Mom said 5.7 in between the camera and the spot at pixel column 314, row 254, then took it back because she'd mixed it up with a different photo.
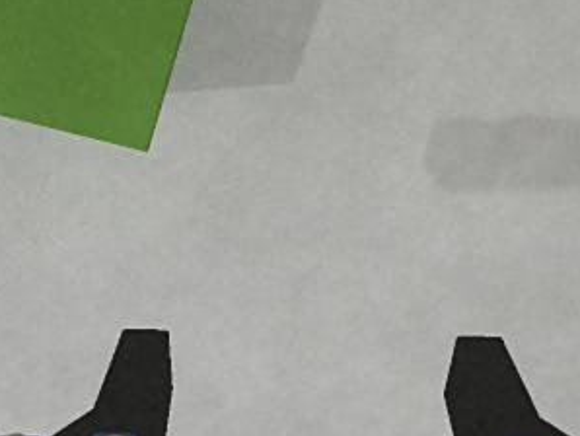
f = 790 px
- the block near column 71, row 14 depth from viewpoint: 6.5 in
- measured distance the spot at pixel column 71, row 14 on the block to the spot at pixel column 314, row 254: 4.7 in
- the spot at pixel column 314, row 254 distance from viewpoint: 10.1 in
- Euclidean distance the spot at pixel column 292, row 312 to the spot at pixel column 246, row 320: 0.6 in
